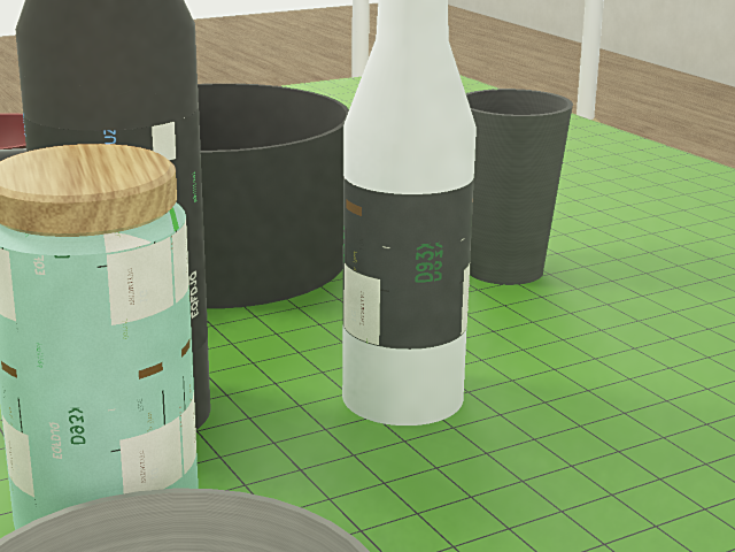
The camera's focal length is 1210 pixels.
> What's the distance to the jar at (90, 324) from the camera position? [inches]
around 16.6 inches
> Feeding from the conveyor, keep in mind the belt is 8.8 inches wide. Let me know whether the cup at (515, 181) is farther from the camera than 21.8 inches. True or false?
true
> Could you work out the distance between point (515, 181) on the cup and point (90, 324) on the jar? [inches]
around 13.7 inches
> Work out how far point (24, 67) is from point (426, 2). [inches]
around 6.7 inches
